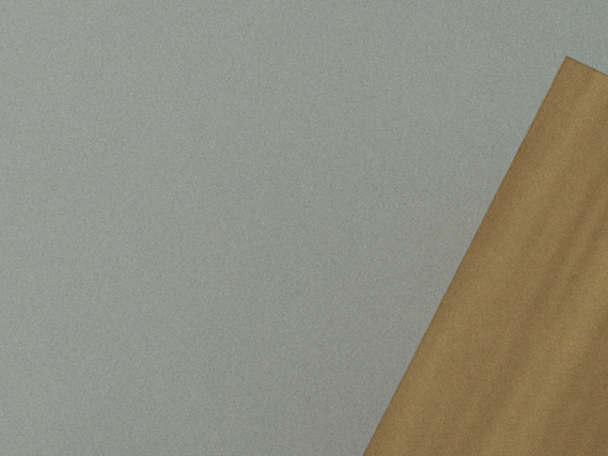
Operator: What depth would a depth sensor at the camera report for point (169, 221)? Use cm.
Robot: 47.1 cm
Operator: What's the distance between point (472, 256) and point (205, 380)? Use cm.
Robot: 6.2 cm
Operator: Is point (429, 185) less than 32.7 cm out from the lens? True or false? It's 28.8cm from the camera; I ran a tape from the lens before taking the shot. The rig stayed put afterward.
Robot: true
